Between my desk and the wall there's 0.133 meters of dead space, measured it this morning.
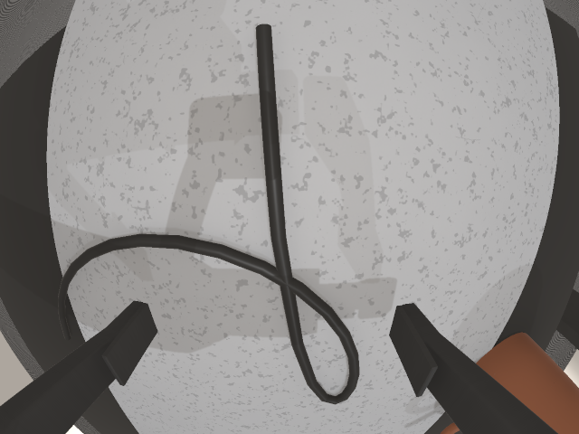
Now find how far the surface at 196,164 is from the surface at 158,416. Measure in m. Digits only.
0.219

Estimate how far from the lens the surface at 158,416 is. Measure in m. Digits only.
0.145

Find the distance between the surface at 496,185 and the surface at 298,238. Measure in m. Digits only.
0.102

